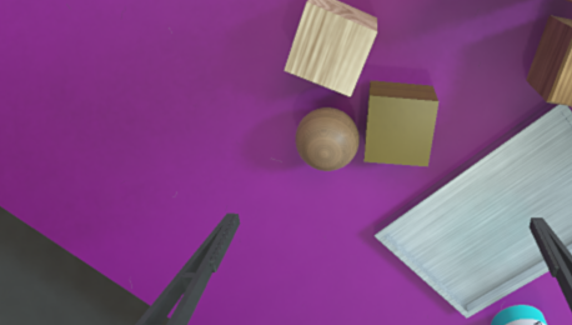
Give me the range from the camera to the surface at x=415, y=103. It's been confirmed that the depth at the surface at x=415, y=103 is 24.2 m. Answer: About 24.2 cm, going by the photo. Is 24.2 m a typo?
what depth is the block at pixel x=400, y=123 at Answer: Around 25 cm.
